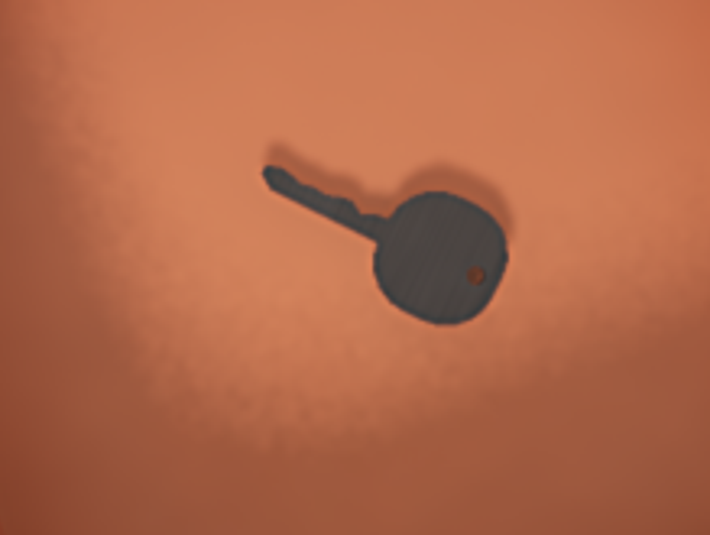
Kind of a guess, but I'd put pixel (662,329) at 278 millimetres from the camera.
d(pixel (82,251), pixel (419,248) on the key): 71 millimetres.
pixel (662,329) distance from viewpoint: 243 millimetres.
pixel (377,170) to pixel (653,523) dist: 96 millimetres.
